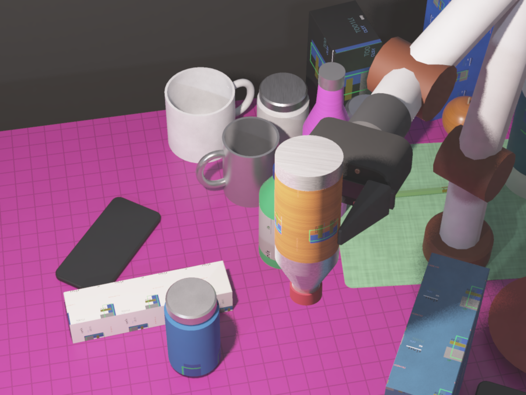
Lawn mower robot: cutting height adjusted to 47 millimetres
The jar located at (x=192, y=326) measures 59 millimetres across.
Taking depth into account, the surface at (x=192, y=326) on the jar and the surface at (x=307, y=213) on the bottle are 323 millimetres apart.
